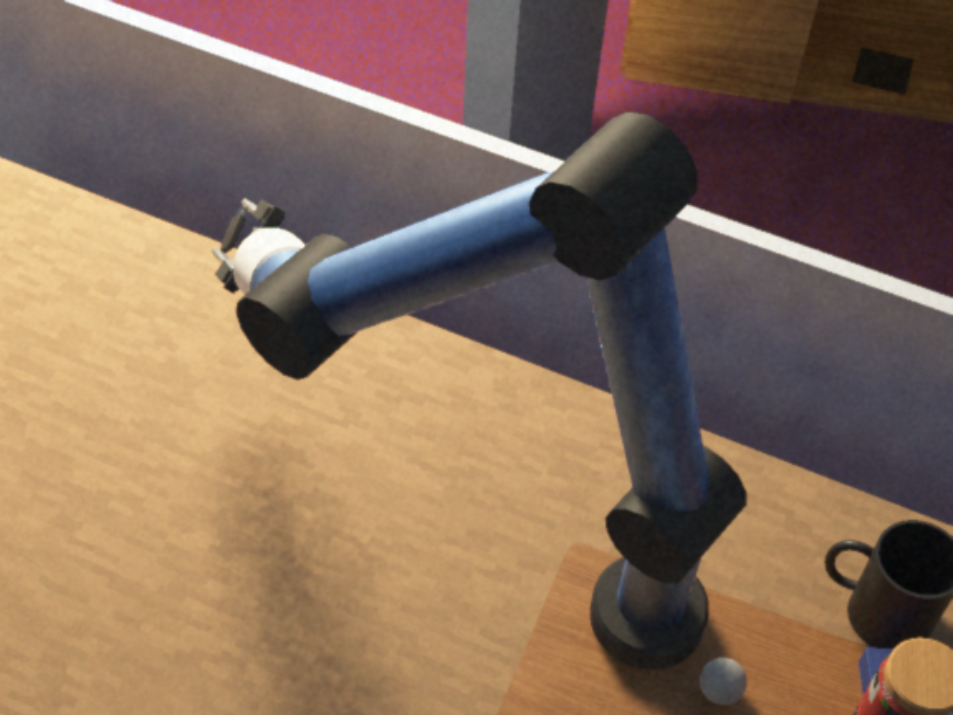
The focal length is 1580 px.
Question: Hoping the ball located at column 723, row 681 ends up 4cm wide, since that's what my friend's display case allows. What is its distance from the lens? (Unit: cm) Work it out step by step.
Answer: Real size ≈ 4.1 cm
Edge pixels: (706, 664), (739, 697)
Apparent size = √((739 − 706)² + (697 − 664)²) = 47 px
Distance = focal length × real size / apparent size = 1580 × 4.1 / 47 = 137.8 cm
